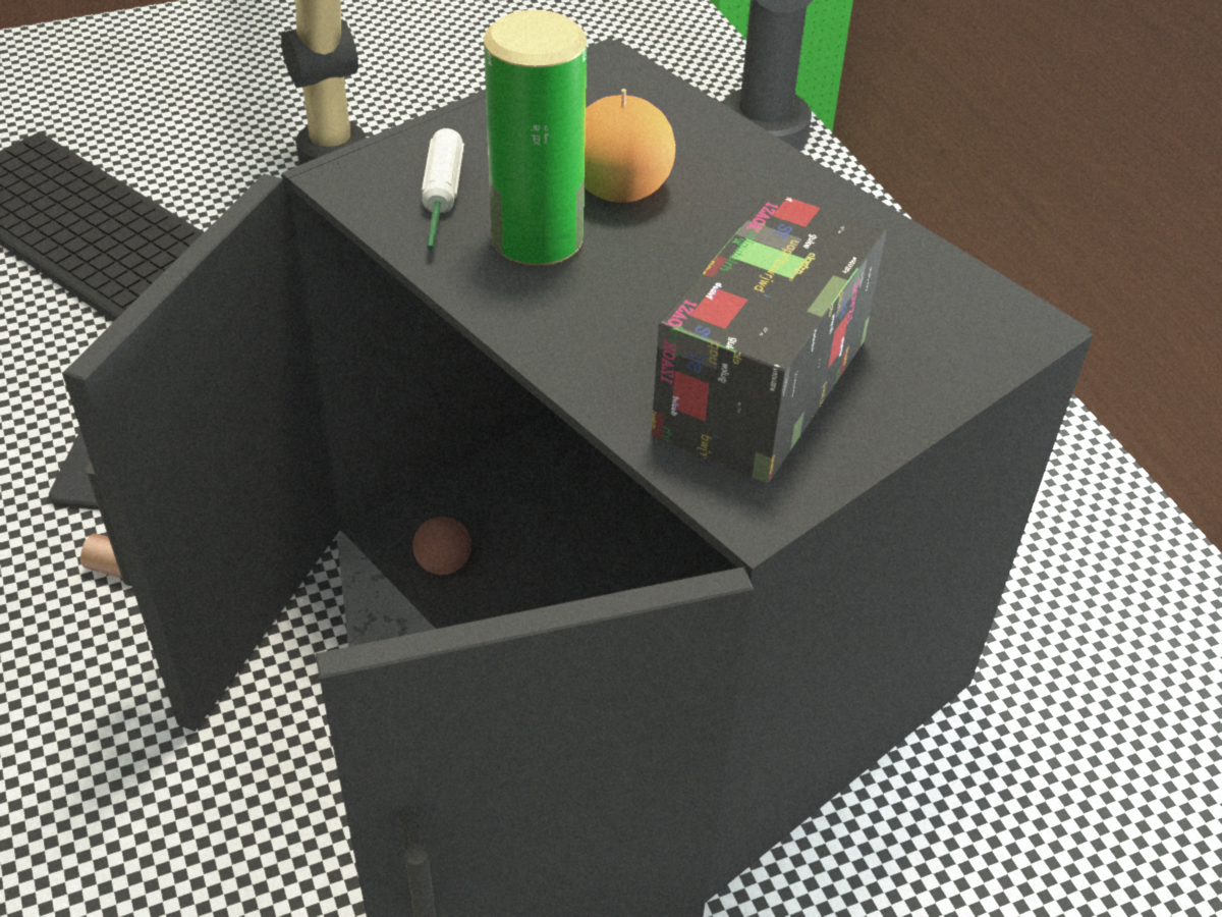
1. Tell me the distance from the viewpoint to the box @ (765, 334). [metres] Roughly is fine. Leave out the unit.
0.67
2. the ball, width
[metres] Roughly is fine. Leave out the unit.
0.04
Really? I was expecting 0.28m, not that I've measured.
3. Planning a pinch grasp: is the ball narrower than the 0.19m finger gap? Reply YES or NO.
YES
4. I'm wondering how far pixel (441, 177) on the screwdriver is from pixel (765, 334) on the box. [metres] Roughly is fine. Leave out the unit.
0.27
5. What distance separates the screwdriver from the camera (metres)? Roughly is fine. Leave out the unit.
0.84
